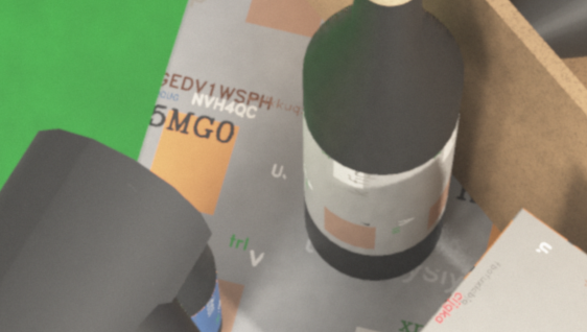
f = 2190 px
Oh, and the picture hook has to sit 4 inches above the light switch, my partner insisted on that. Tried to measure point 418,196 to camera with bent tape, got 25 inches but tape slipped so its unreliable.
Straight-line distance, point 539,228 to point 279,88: 10.5 inches.
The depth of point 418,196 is 42.6 inches.
